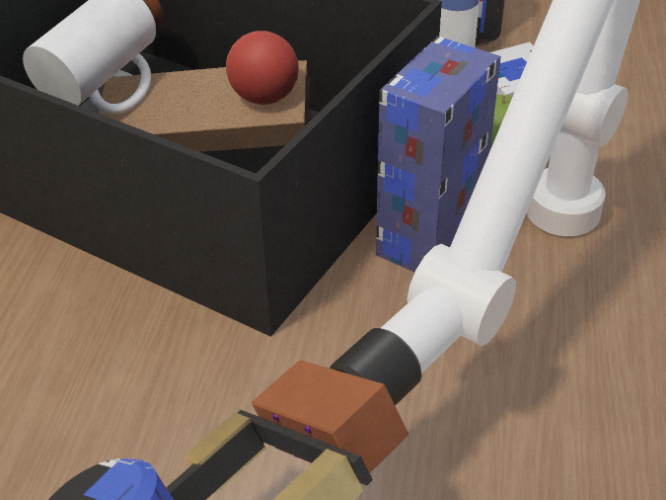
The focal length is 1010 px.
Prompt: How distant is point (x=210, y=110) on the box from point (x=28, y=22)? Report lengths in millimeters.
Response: 234 mm.

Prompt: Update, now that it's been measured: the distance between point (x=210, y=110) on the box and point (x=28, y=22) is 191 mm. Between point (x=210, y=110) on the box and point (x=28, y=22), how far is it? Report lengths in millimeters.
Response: 191 mm.

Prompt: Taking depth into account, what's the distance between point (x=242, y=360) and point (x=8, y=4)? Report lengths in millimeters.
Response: 363 mm.

